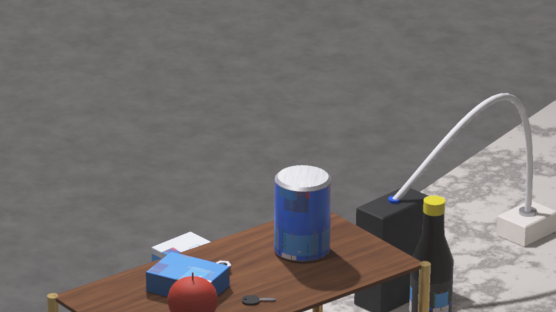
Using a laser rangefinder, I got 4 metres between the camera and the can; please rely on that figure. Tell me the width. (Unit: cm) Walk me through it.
Distance from the camera ≈ 400.0 cm (your figure)
Edges: (274, 213), (330, 214)
Apparent size = √((330 - 274)² + (214 - 213)²) = 56 px
Focal length ≈ 3050 px
Actual size = distance from the camera · apparent size / focal length = 400.0 · 56 / 3050 = 7.3 cm
